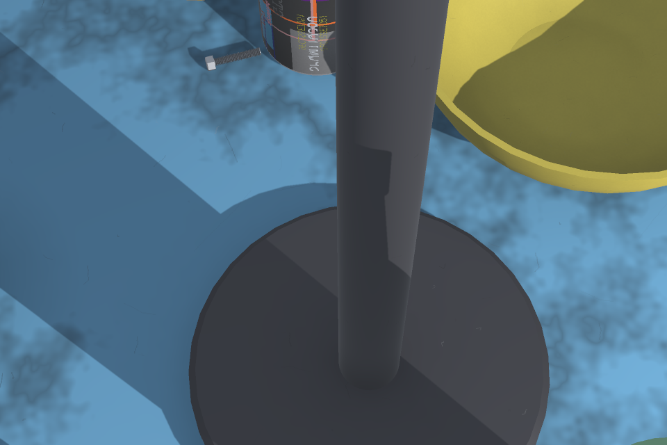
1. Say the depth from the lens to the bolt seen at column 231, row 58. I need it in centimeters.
51.3
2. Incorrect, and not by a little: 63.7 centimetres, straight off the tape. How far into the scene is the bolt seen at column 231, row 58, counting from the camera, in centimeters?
63.7
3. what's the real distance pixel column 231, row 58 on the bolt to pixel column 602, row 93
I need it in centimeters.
21.2
